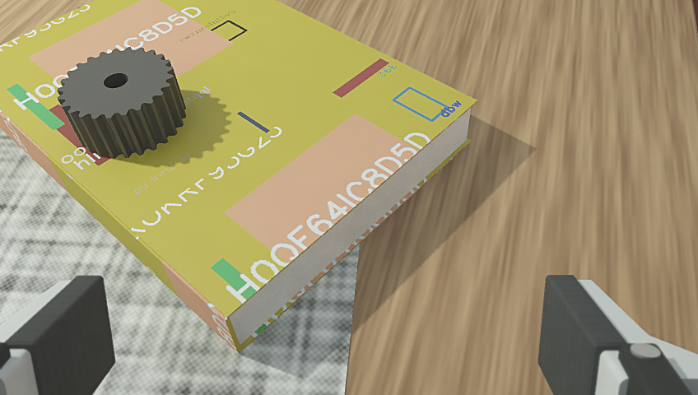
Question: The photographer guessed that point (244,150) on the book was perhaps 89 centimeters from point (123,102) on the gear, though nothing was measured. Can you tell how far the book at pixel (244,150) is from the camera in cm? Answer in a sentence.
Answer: In camera coordinates, the book at pixel (244,150) has a depth of 26.4 cm.

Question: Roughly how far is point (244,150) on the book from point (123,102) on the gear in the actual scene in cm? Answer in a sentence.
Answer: The straight-line distance between point (244,150) on the book and point (123,102) on the gear is 5.5 cm.

